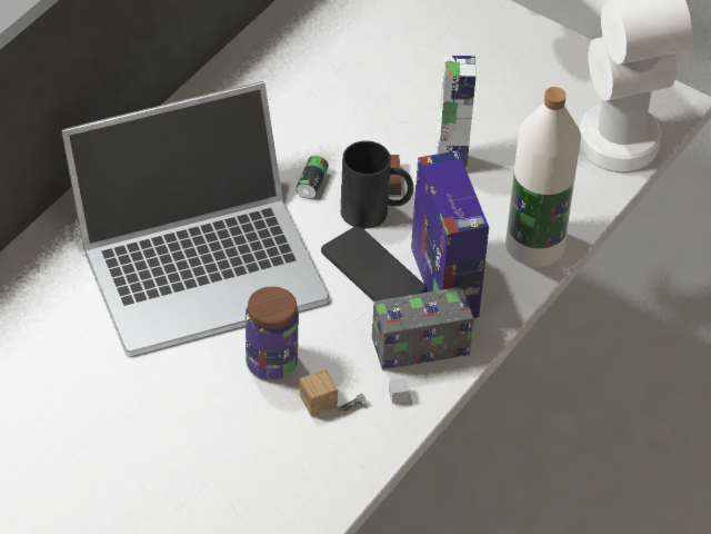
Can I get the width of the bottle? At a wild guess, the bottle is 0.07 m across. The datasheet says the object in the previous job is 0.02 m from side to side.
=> 0.09 m.
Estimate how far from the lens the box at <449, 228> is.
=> 3.25 m.
